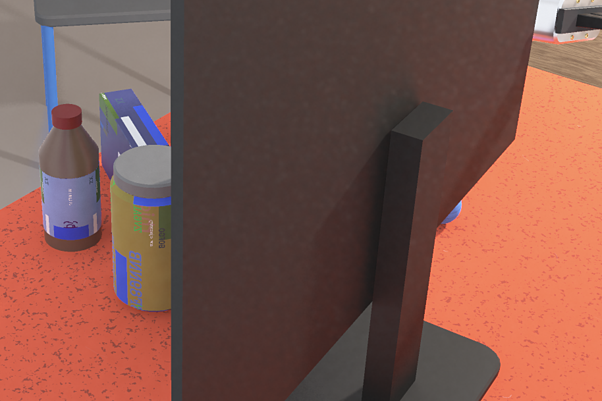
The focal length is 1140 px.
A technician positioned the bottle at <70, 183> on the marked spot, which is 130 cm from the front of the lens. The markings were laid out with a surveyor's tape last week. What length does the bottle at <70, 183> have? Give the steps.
Depth ≈ 130.0 cm (your figure)
Endpoints: (65, 104), (74, 251)
Apparent size = √((74 − 65)² + (251 − 104)²) = 147 px
True size = depth × apparent size ÷ focal length = 130.0 × 147 ÷ 1140 = 16.8 cm
